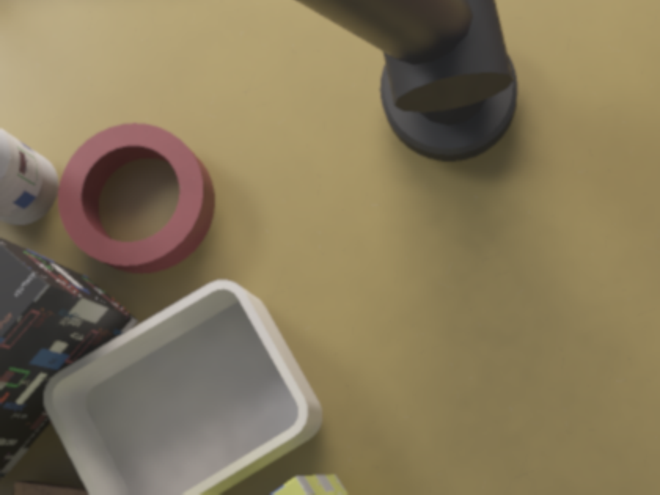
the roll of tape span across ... 0.119 m
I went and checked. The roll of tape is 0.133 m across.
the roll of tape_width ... 0.133 m
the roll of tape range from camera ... 1.234 m
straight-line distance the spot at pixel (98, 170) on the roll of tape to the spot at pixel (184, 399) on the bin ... 0.214 m
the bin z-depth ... 1.217 m
